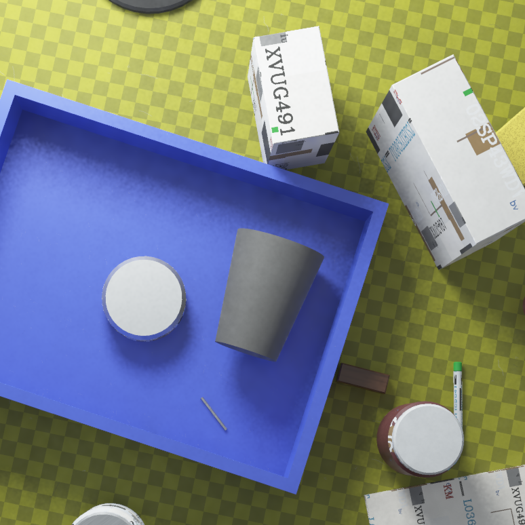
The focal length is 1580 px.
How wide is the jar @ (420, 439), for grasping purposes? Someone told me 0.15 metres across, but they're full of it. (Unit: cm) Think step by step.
Depth: about 149.6 cm
Endpoints: (420, 401), (420, 476)
Span in pixels = 476 - 401 = 75 px
Actual span = depth * span in pixels / focal length = 149.6 * 75 / 1580 = 7.1 cm
